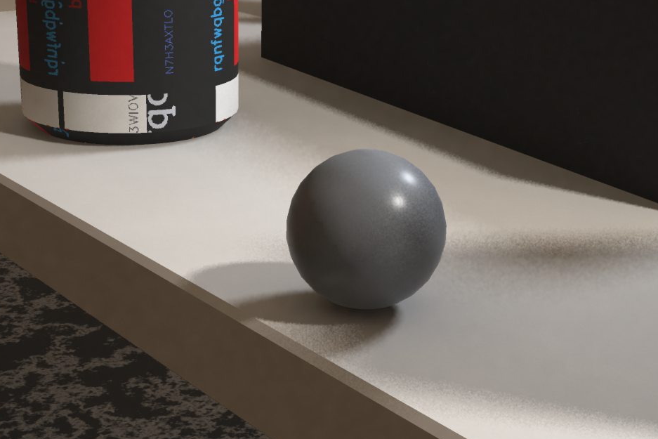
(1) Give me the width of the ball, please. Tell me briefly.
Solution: I'd say 3.9 cm.
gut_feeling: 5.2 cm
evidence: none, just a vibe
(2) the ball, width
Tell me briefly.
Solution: Something like 3.9 cm.
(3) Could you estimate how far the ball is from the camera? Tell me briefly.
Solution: I'd say 29 cm.
